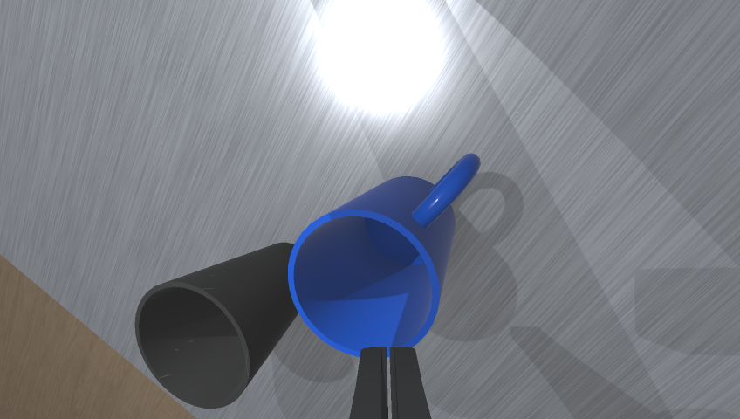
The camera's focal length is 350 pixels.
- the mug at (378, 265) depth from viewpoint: 24.9 cm
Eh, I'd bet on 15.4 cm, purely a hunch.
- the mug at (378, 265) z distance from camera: 24.9 cm
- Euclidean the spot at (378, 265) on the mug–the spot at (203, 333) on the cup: 13.1 cm
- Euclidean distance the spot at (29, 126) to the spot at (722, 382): 61.6 cm
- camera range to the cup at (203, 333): 24.3 cm
